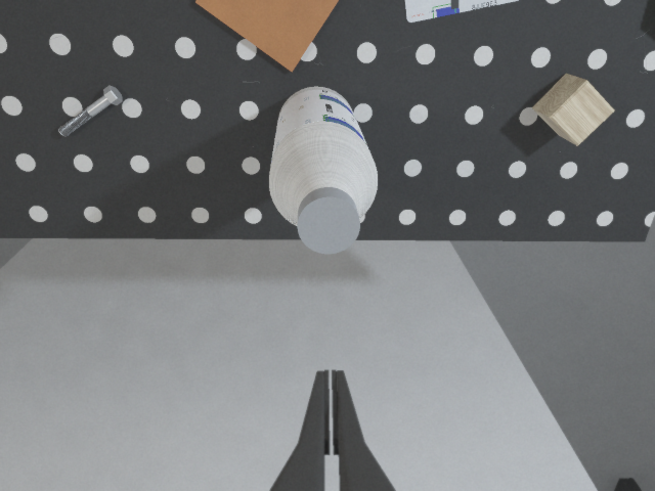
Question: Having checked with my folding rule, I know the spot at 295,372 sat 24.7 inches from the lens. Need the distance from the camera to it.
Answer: 24.7 inches

